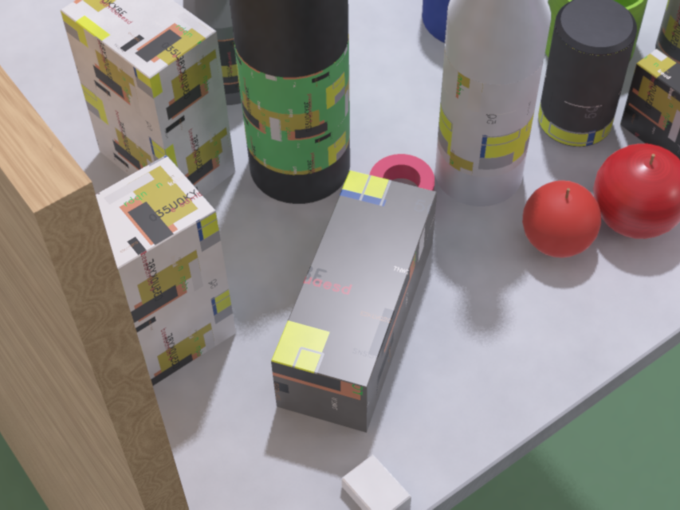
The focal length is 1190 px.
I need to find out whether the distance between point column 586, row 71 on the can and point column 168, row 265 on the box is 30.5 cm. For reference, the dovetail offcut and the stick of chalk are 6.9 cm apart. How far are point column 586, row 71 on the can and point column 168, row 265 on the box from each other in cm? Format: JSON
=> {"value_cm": 38.3}
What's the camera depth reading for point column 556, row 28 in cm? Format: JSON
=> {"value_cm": 96.5}
